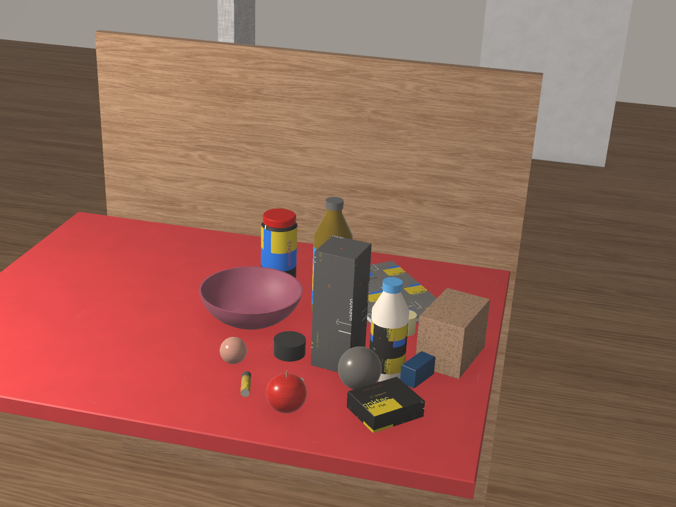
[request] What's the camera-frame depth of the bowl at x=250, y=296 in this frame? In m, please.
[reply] The z-distance from the camera to the bowl at x=250, y=296 is 1.69 m.
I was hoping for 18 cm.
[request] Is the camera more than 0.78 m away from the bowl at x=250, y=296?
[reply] Yes
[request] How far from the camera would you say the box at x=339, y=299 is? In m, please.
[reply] The camera is separated from the box at x=339, y=299 by 1.44 m.
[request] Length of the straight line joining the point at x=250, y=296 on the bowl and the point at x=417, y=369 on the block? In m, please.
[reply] From the point at x=250, y=296 on the bowl to the point at x=417, y=369 on the block it is 0.38 m.
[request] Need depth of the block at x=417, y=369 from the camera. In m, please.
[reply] The block at x=417, y=369 has a depth from the camera of 1.45 m.
